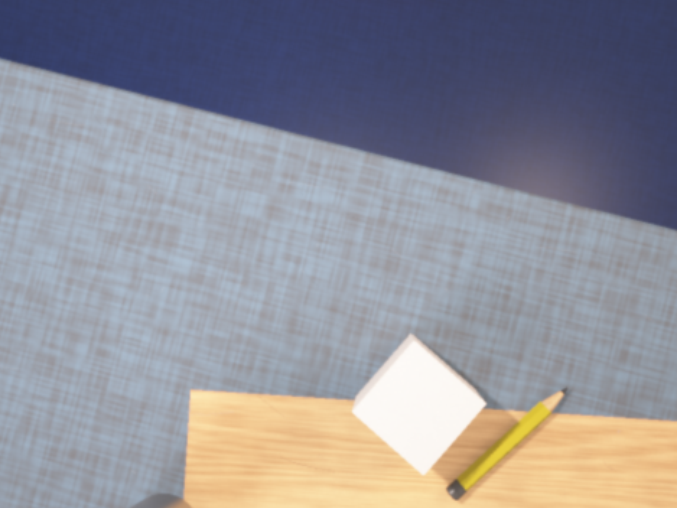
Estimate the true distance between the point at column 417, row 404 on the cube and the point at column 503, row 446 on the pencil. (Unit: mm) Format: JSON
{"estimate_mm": 81}

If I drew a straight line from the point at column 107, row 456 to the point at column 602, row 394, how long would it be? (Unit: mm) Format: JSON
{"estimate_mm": 333}

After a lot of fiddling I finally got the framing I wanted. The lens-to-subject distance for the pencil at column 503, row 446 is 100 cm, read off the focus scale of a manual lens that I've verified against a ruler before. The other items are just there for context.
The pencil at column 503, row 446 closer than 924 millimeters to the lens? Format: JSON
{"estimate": false}

